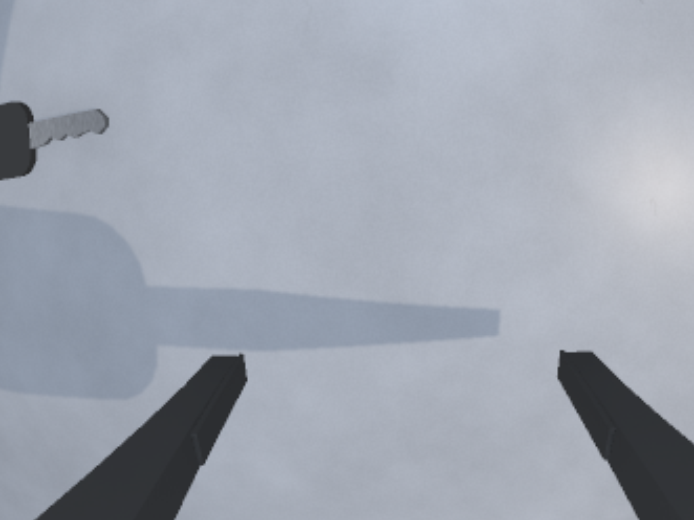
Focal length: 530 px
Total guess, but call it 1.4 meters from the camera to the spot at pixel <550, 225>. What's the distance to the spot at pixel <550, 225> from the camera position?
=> 0.146 meters
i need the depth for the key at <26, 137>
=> 0.155 meters
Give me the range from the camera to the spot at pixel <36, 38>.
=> 0.15 meters
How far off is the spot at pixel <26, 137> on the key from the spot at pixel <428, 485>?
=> 0.183 meters
